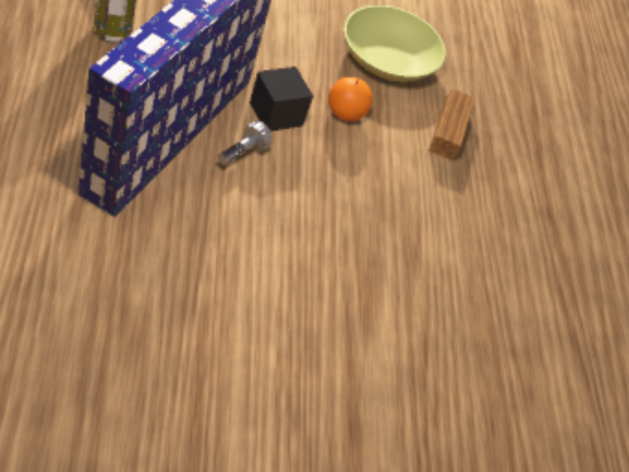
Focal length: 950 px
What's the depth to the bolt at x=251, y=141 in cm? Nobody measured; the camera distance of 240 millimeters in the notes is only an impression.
121.8
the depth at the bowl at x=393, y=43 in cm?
145.2
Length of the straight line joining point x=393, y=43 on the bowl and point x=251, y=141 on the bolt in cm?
35.3
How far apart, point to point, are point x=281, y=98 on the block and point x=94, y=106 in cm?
29.9
